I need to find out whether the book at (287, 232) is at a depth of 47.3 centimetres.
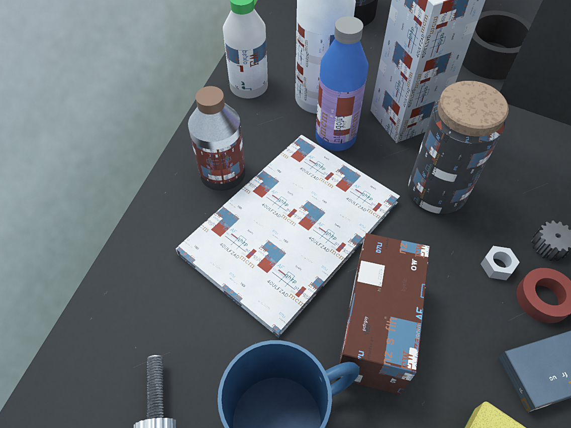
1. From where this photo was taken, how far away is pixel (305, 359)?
Roughly 42.7 centimetres.
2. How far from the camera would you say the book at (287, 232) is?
Roughly 58.6 centimetres.
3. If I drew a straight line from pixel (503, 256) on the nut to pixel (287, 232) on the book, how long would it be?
Roughly 24.7 centimetres.
